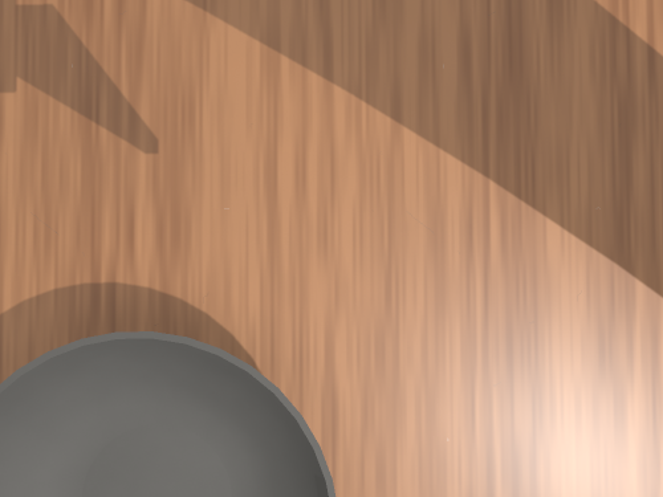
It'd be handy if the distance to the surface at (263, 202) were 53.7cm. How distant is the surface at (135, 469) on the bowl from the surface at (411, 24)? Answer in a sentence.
The vector from the surface at (135, 469) on the bowl to the surface at (411, 24) has a length of 25.8cm.
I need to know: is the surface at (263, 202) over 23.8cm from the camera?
yes
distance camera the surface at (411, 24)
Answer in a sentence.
The surface at (411, 24) sits 31.5cm from the camera.
